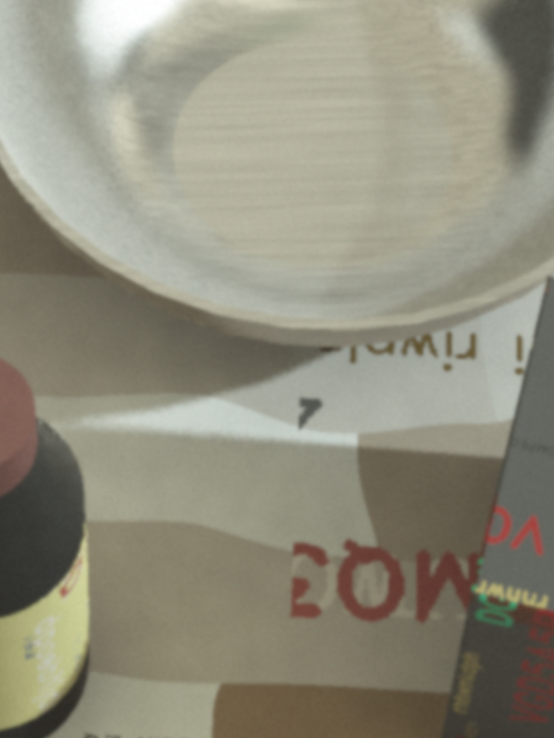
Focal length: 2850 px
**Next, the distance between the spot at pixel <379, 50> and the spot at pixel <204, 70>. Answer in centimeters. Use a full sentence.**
Between the spot at pixel <379, 50> and the spot at pixel <204, 70>, the distance is 5 cm.

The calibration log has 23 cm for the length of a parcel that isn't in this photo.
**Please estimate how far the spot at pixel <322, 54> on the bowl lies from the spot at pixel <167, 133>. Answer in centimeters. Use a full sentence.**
The direct distance between the spot at pixel <322, 54> on the bowl and the spot at pixel <167, 133> works out to 5.2 cm.

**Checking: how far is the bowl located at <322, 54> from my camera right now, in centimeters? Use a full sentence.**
The distance from the camera to the bowl located at <322, 54> is 79.4 cm.

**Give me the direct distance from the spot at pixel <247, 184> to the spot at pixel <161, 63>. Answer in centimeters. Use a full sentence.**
The distance from the spot at pixel <247, 184> to the spot at pixel <161, 63> is 4.6 cm.

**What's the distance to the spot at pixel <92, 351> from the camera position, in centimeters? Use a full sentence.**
The spot at pixel <92, 351> sits 74.3 cm from the camera.

